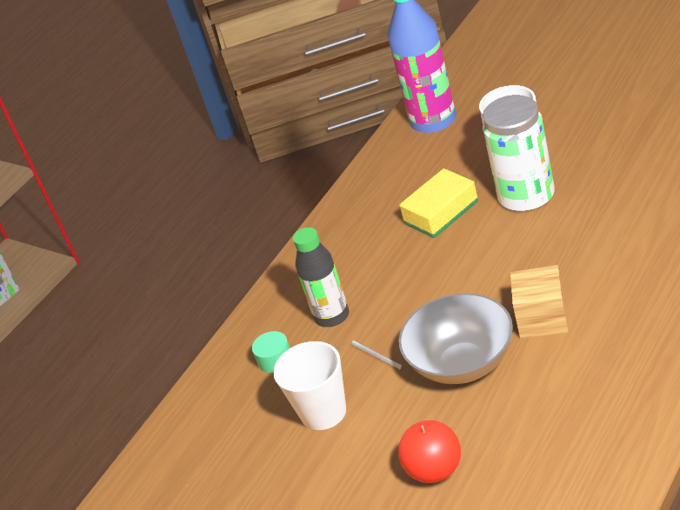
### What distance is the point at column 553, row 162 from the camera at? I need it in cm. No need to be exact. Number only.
187

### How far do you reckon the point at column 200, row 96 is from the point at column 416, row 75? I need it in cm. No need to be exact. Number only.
192

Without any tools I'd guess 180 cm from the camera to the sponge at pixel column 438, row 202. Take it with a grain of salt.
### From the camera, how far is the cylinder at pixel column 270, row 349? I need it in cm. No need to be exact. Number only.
169

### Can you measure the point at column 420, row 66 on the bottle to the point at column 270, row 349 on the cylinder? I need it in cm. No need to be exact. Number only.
48

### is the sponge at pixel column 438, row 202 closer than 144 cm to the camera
No.

